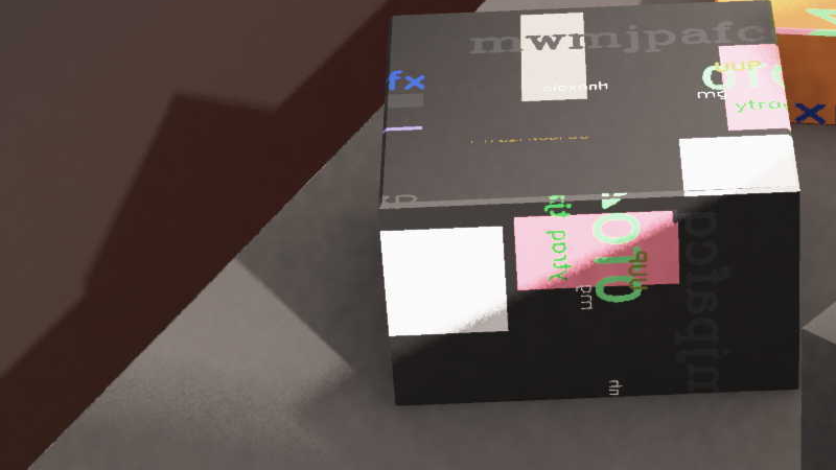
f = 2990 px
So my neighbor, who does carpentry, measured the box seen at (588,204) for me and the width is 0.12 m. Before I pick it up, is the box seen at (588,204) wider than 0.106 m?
yep
